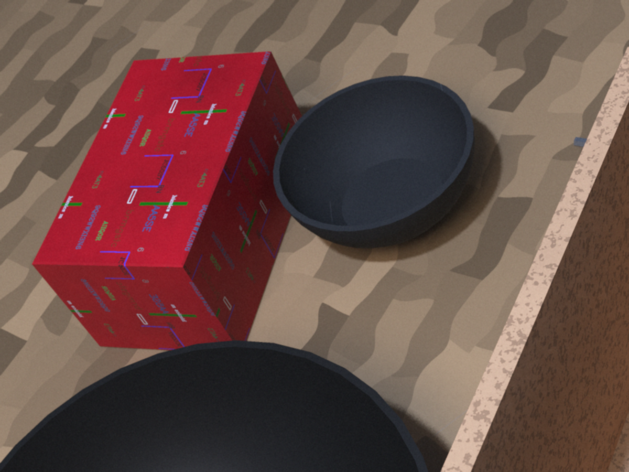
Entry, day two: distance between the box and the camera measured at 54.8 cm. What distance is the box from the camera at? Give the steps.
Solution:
Distance from the camera ≈ 54.8 cm (given)
So the depth is 54.8 cm.
